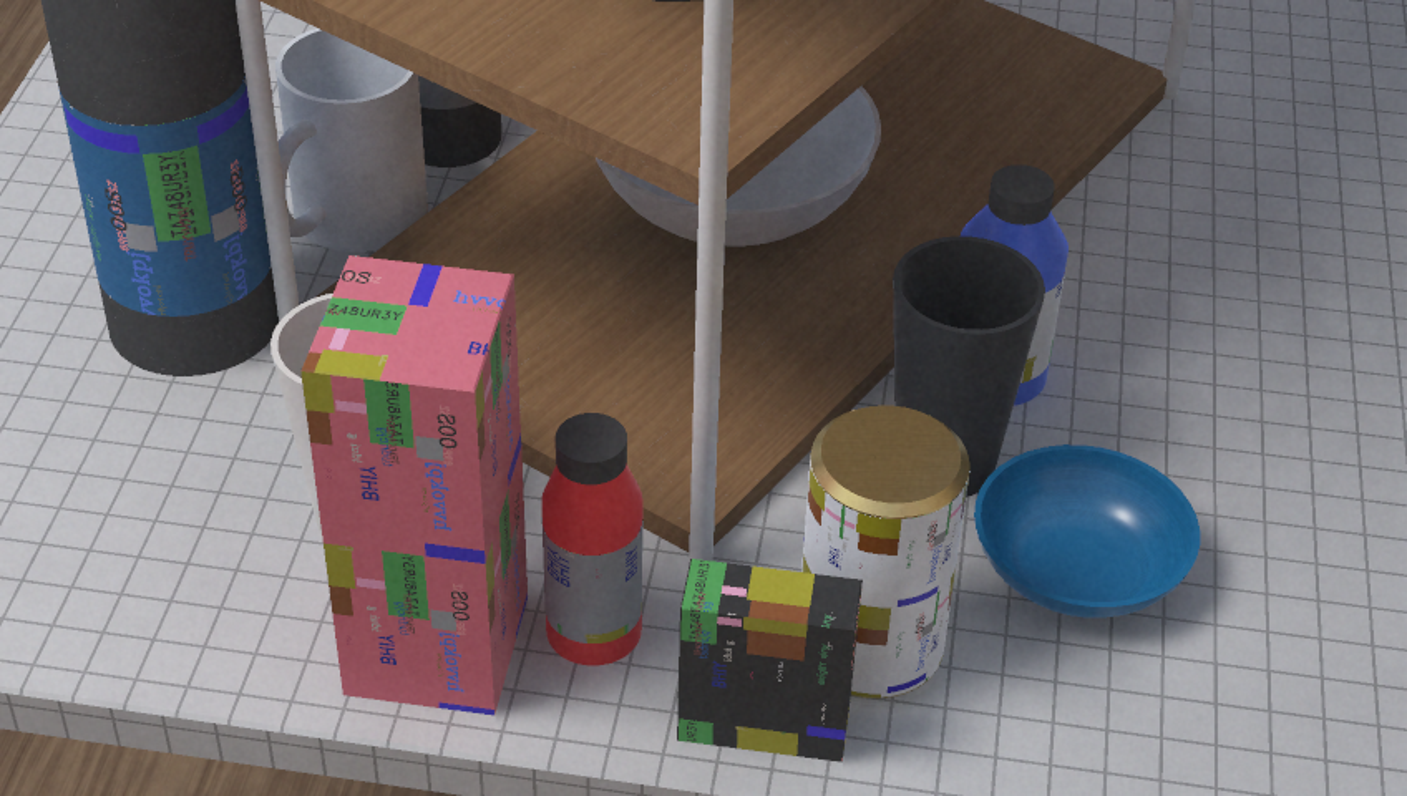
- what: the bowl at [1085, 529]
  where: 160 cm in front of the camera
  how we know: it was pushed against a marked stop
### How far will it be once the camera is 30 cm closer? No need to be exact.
130 cm

